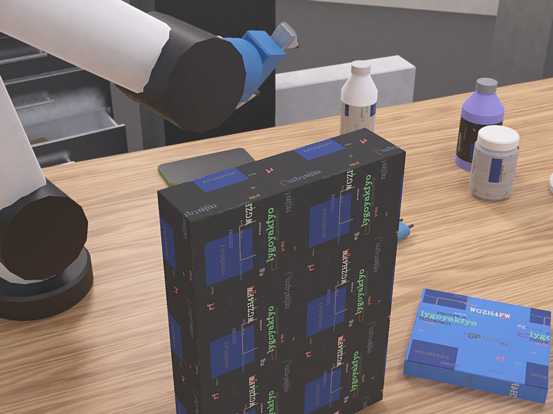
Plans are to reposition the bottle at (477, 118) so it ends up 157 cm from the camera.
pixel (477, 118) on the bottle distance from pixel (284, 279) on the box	63 cm
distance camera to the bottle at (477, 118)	120 cm
